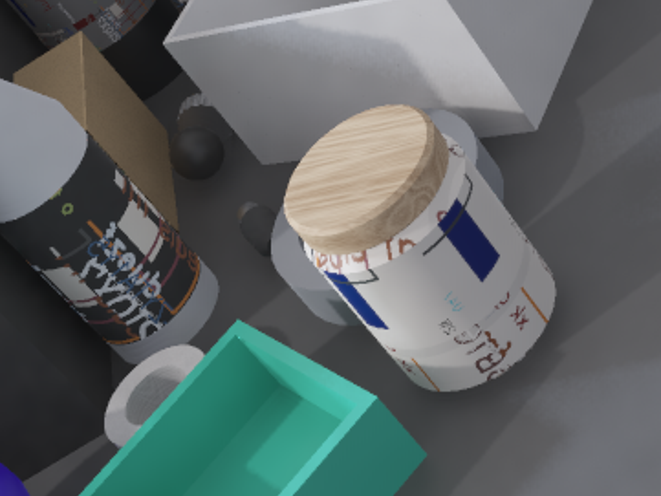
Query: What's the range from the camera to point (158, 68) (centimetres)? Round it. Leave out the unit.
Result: 100
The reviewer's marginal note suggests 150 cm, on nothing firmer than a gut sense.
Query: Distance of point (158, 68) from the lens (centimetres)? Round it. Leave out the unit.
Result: 100
